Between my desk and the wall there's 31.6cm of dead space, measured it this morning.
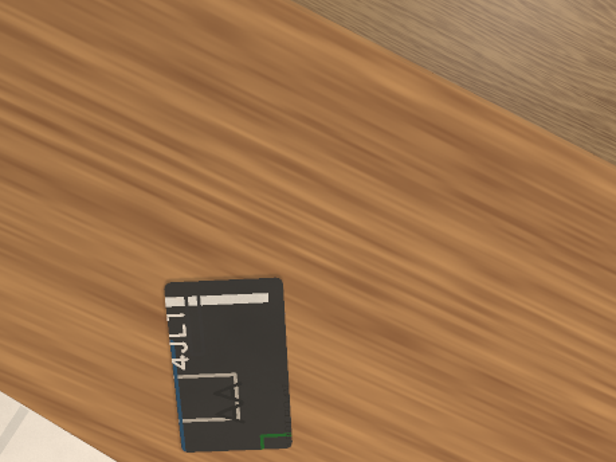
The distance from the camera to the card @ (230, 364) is 25.8cm.
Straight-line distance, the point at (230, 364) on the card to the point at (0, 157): 13.5cm.
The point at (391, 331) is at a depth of 25.6cm.
